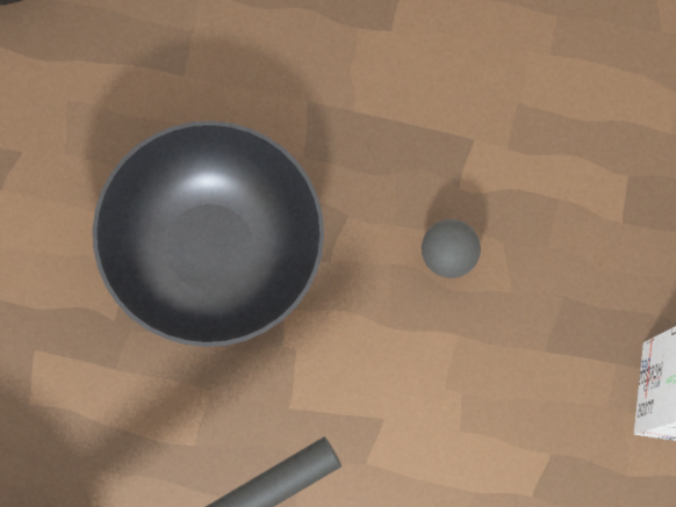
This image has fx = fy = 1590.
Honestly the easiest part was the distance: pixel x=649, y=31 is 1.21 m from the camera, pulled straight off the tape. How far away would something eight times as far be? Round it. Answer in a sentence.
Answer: Going by the figure you gave, it's 9.68 m.
